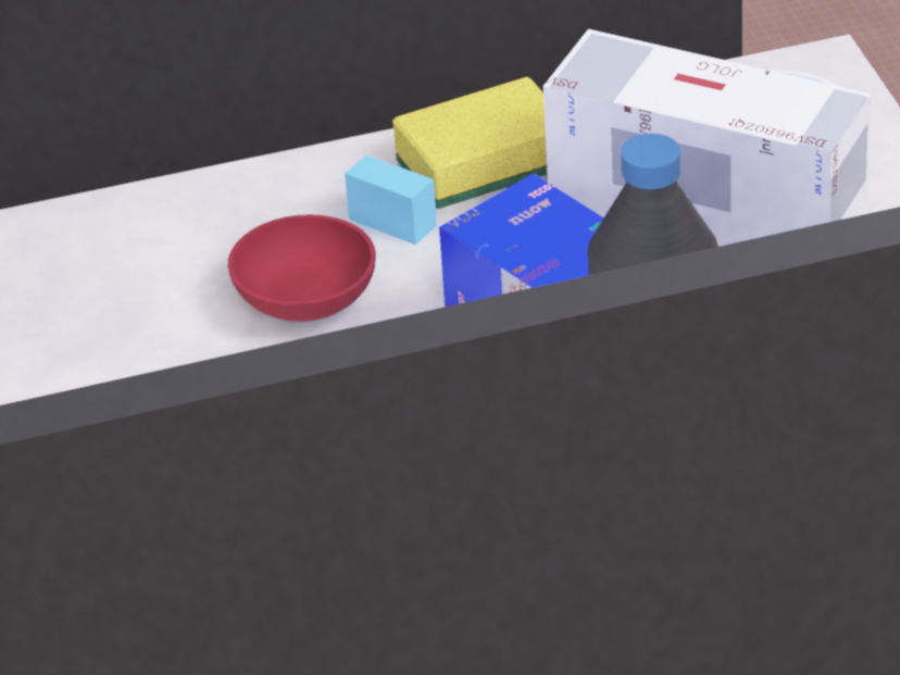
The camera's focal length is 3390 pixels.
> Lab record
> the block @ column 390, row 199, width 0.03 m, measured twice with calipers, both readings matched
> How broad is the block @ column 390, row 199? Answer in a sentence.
Measured across, the block @ column 390, row 199 comes to 0.03 m.
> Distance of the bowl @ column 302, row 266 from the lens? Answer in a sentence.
Along the camera's viewing axis, the bowl @ column 302, row 266 is 1.5 m out.
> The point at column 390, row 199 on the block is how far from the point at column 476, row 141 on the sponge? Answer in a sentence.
The vector from the point at column 476, row 141 on the sponge to the point at column 390, row 199 on the block has a length of 0.05 m.
